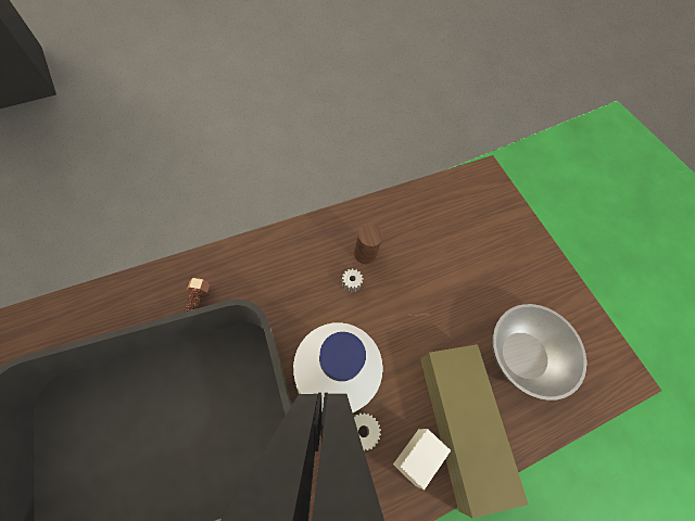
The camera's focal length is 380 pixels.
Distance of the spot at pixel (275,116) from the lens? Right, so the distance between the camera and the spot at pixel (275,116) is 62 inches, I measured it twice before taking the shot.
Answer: That's given as 62 inches.
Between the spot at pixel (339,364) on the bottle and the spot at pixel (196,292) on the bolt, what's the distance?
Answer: 9.5 inches
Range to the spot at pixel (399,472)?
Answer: The depth is 15.3 inches.
